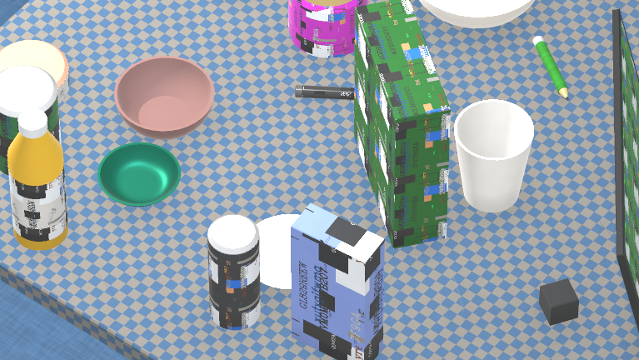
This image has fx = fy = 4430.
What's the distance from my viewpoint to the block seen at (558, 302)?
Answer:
4.61 metres
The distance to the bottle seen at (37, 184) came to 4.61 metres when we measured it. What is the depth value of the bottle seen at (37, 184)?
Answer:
4.61 metres
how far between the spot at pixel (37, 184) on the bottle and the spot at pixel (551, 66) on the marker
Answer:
0.61 metres
